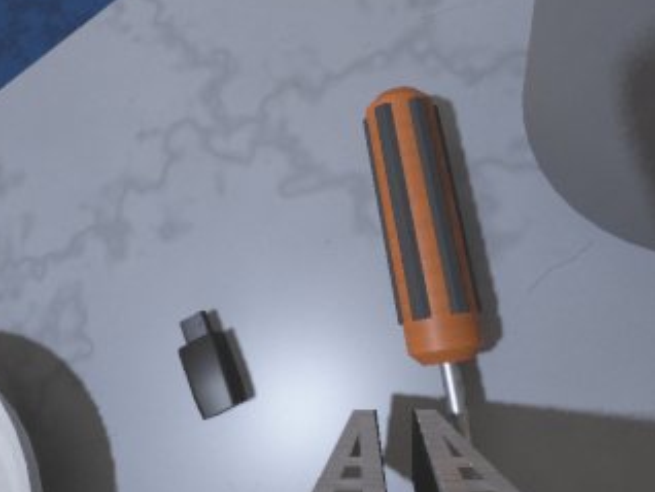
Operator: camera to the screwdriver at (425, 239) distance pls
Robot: About 12.4 centimetres.
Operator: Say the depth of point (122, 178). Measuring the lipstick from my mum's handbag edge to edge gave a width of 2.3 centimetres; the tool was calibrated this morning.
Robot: About 17.2 centimetres.
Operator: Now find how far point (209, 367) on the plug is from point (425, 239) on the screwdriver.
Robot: About 6.6 centimetres.
